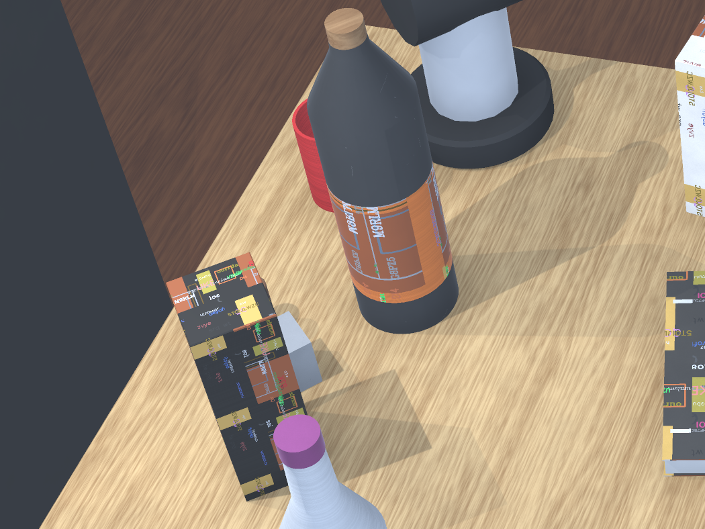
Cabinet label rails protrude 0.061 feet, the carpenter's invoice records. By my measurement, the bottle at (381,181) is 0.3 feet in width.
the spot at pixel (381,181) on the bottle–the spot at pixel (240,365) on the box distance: 0.7 feet
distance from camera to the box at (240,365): 5.1 feet
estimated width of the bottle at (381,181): 0.3 feet
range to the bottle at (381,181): 5.4 feet
